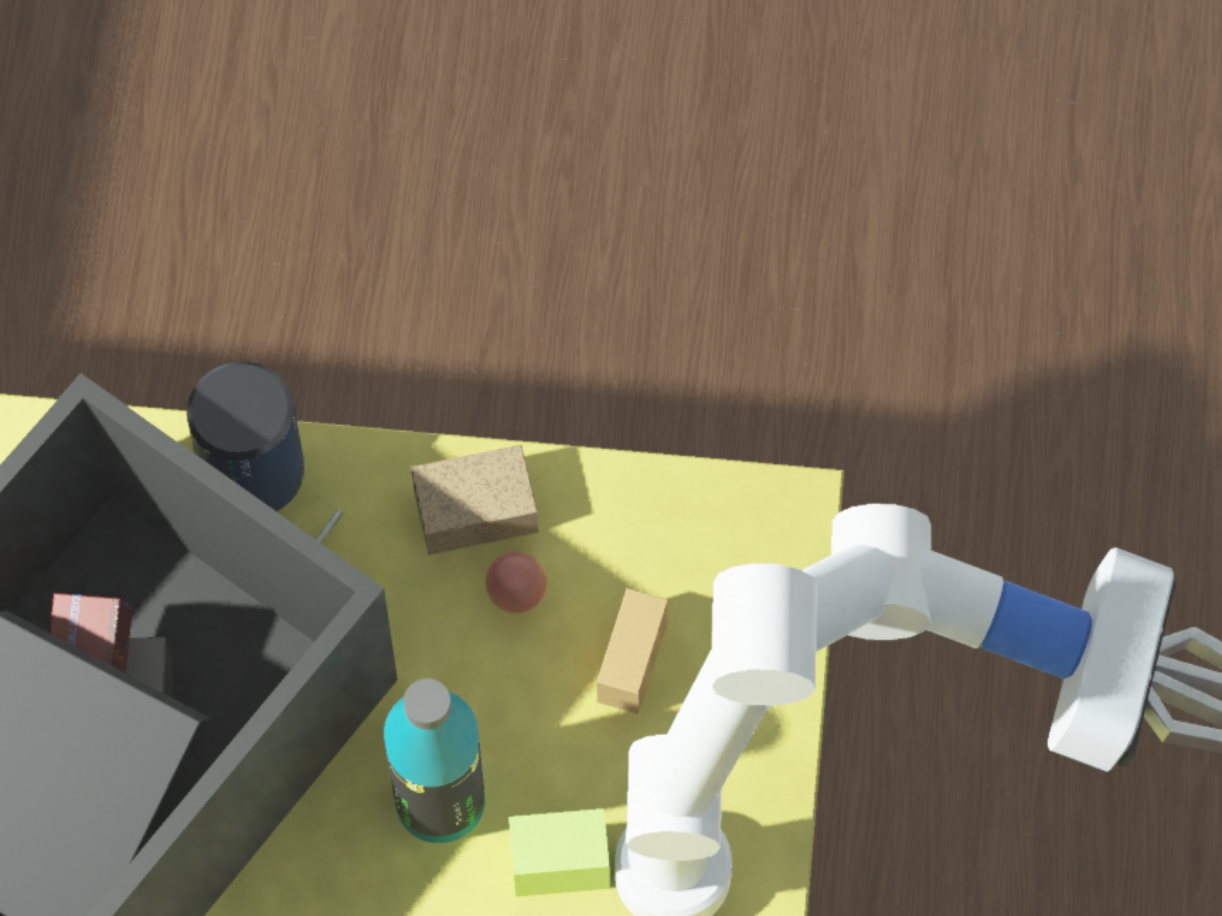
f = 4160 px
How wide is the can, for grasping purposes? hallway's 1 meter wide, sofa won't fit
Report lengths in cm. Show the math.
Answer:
Depth ≈ 287.7 cm
Endpoints: (195, 385), (304, 462)
Apparent size = sqrt((304 - 195)^2 + (462 - 385)^2) = 133 px
Physical size = depth * apparent size / focal length = 287.7 * 133 / 4160 = 9.2 cm
